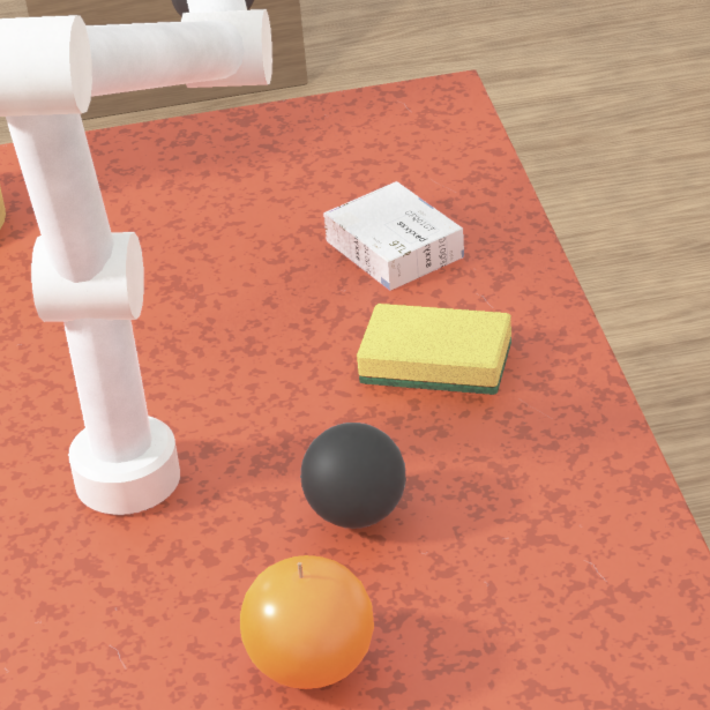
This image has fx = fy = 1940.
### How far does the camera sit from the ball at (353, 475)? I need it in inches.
46.9 in

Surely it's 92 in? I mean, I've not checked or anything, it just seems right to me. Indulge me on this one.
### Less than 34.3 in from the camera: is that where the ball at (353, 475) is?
no

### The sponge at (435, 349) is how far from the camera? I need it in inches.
52.6 in

